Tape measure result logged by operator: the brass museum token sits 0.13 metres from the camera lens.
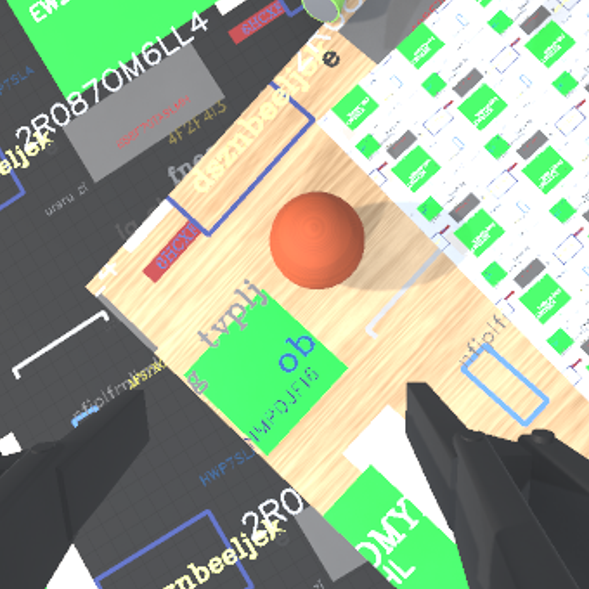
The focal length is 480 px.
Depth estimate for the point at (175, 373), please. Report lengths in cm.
31.7
